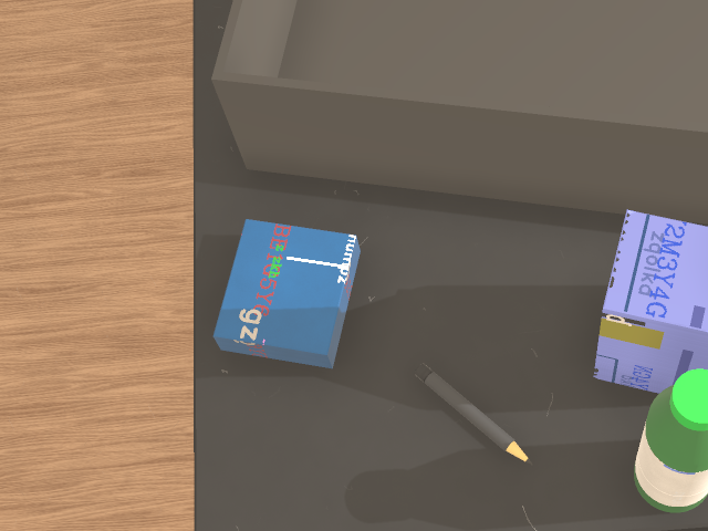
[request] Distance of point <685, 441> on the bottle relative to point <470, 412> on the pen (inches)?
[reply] 6.8
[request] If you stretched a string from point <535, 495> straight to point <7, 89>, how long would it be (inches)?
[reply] 52.5
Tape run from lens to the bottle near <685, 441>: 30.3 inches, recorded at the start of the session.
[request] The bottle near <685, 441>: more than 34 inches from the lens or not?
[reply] Nope
